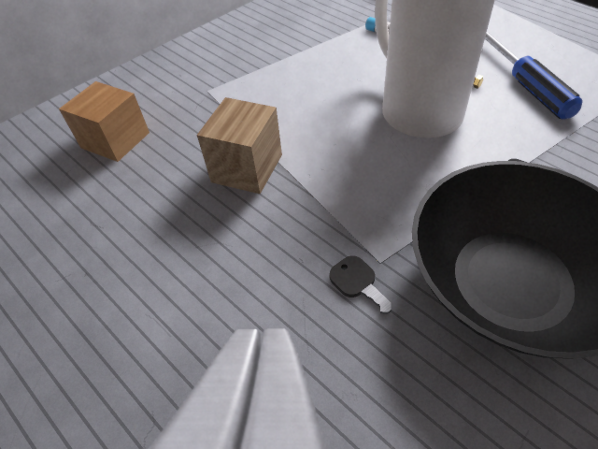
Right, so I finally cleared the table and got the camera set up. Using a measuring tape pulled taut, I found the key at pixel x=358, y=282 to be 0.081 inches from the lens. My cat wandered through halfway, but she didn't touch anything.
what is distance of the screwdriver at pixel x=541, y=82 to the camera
14.4 inches from the camera.
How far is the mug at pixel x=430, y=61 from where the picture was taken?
Roughly 12.1 inches from the viewpoint.
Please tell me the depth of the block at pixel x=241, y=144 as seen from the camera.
Its depth is about 11.8 inches.
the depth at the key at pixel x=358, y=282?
That 0.081 inches doesn't fit this picture. I'd estimate 10.9 inches.
